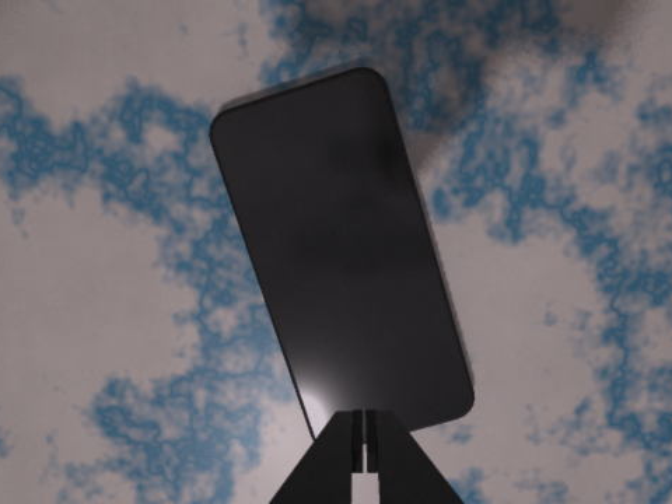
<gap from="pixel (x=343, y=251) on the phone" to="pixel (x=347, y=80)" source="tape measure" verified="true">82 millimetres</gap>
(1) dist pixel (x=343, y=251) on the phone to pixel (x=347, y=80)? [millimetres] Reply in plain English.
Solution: Based on your figure, 82 millimetres.
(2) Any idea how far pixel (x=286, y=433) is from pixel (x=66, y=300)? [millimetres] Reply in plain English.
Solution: It comes to 139 millimetres.
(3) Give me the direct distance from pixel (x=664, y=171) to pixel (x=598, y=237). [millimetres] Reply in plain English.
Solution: It comes to 45 millimetres.
